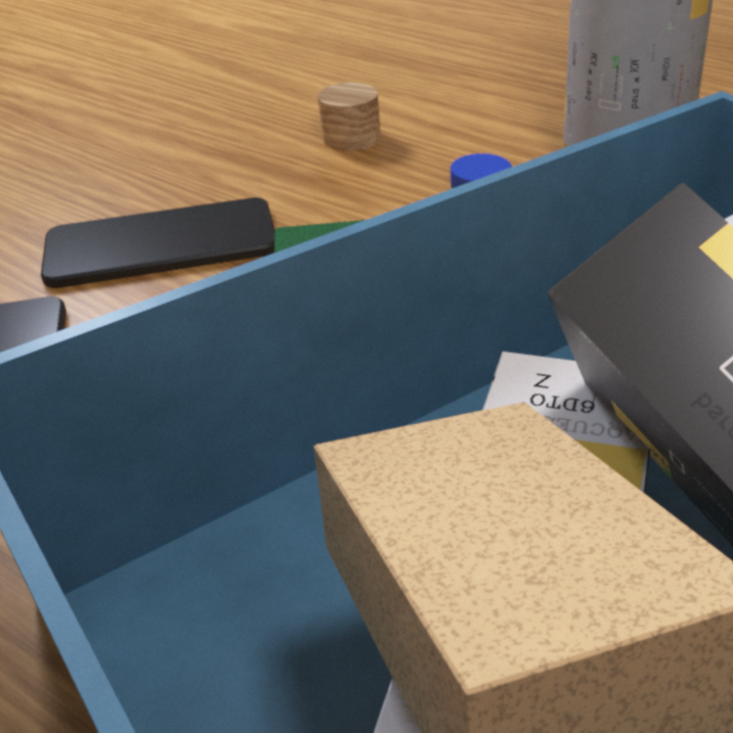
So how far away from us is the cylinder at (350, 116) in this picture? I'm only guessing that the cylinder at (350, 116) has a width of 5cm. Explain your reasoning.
True span: about 4.4 cm
Opposite edges: (320, 119), (378, 114)
Span in the image = sqrt((378 - 320)^2 + (119 - 114)^2) = 58 px
Focal length: about 940 px
Distance = focal length * true span / span in the image = 940 * 4.4 / 58 = 71.3 cm
